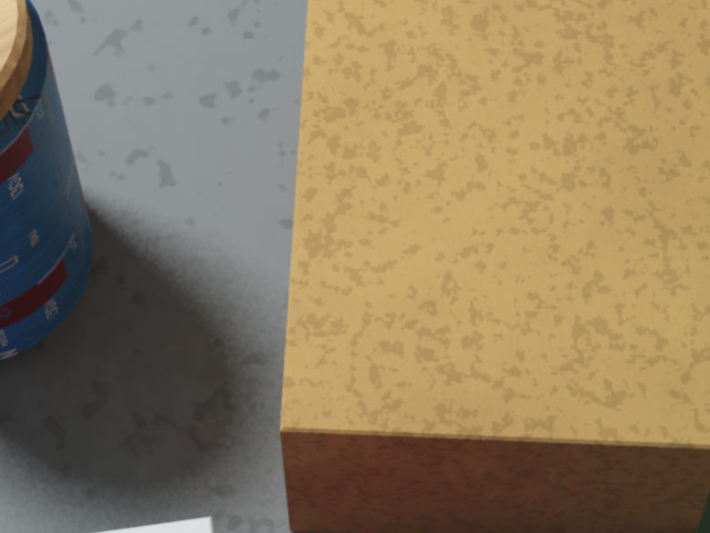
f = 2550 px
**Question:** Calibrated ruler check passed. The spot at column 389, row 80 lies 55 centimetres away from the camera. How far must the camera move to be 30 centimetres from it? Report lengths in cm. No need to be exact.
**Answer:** That would be 25 centimetres.

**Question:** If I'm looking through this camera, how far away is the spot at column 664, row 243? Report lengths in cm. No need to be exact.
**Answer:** Depth: 53 centimetres.

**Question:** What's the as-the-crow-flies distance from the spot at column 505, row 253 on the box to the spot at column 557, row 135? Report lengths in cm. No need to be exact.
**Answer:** It comes to 3 centimetres.

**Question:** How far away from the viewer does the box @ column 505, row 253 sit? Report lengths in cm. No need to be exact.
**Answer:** The camera is 53 centimetres from the box @ column 505, row 253.

